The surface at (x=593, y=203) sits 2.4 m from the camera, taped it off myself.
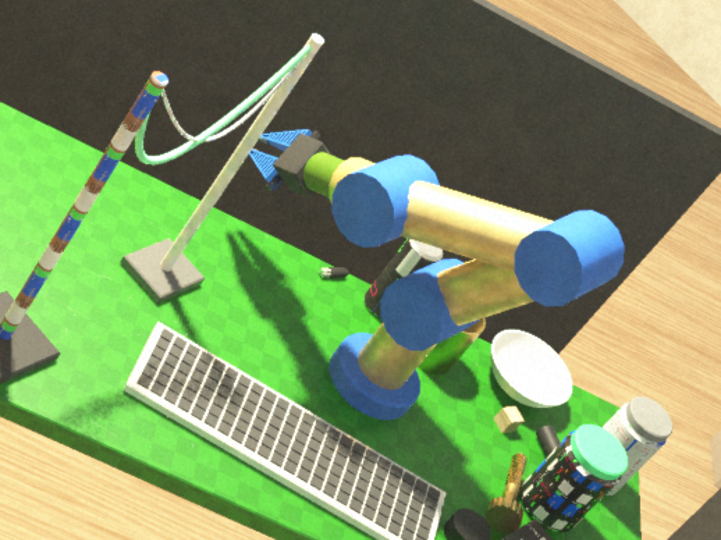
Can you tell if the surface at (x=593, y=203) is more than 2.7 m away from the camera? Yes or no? no
